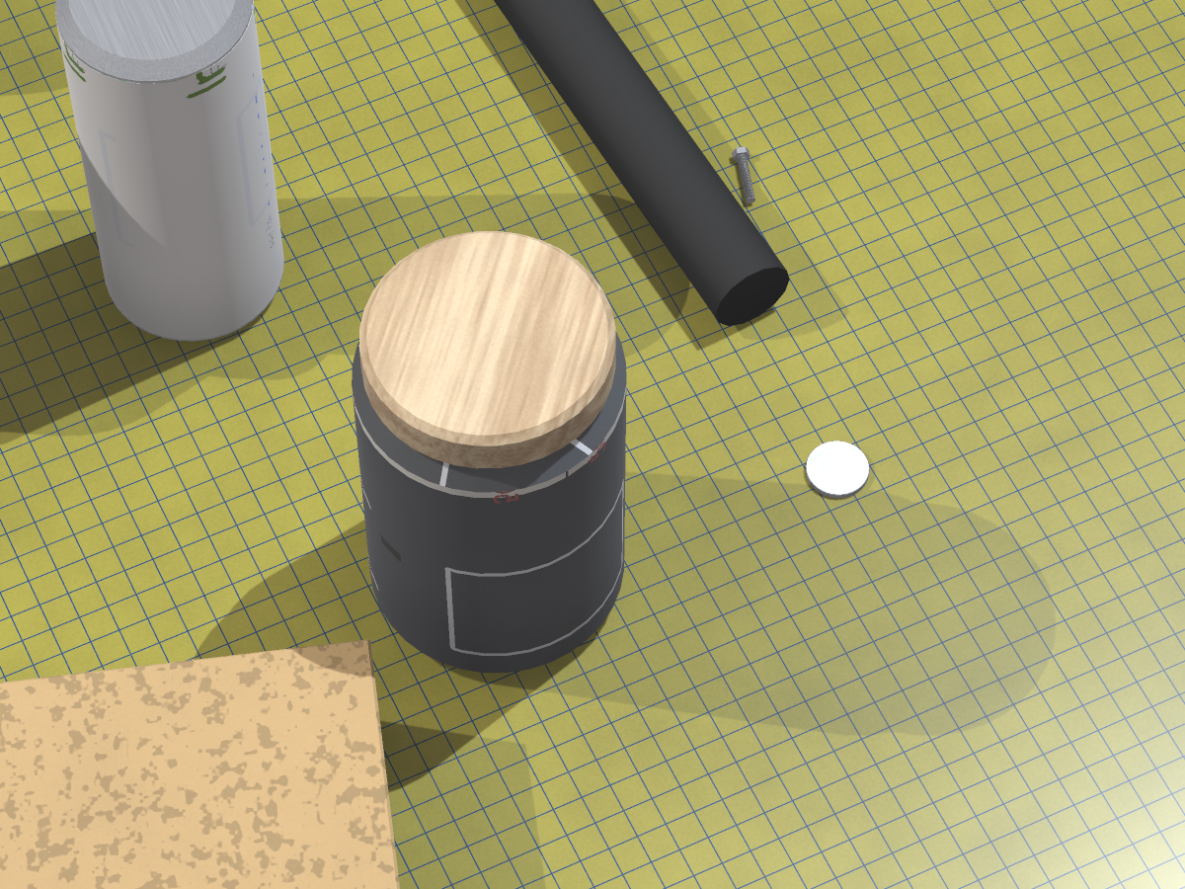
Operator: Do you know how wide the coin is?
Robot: Approx. 0.7 inches.
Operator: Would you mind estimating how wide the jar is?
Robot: Approx. 2.8 inches.
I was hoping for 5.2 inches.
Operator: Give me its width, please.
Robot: Approx. 2.8 inches.
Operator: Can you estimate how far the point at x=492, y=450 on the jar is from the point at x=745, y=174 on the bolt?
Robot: Approx. 8.5 inches.
